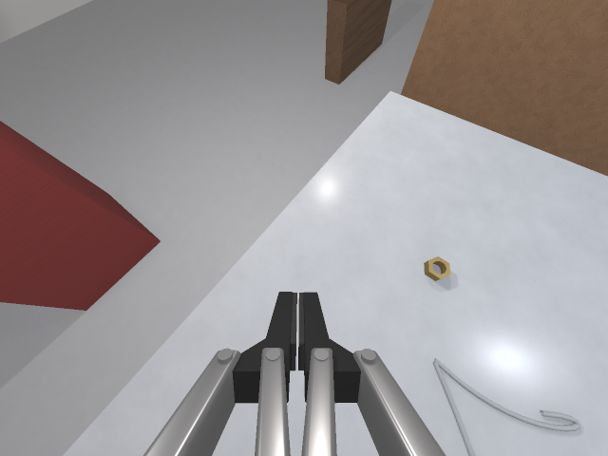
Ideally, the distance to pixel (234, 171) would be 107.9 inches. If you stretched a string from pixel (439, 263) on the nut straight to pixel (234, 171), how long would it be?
56.2 inches.
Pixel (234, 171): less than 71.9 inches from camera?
Yes.
